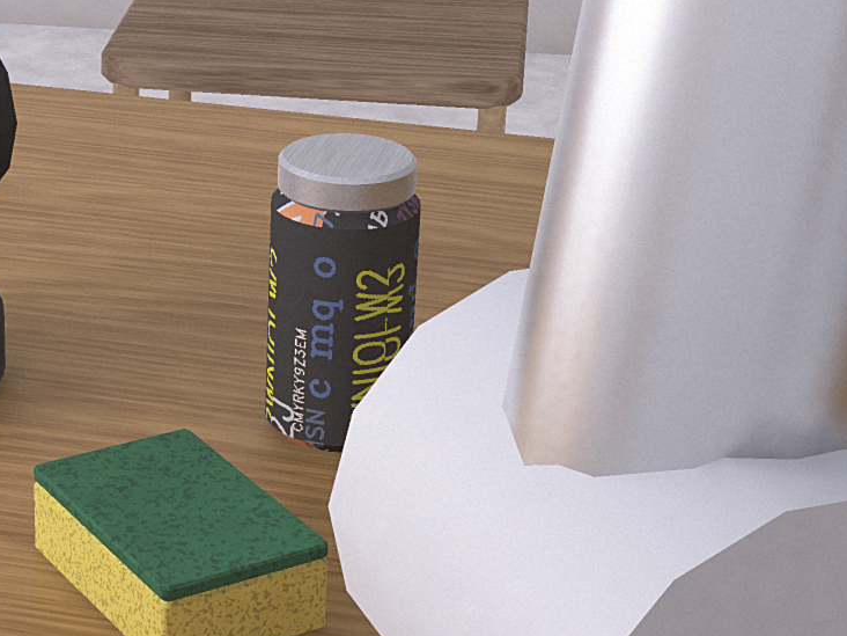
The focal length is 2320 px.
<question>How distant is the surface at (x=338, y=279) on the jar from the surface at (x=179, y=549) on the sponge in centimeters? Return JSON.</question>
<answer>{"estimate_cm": 16}</answer>
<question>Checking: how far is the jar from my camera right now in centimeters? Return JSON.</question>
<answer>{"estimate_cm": 93}</answer>
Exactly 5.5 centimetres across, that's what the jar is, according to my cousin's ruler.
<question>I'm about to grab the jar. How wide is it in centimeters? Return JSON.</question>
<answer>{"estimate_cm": 5.5}</answer>
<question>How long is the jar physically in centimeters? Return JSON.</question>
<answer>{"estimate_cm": 12.1}</answer>
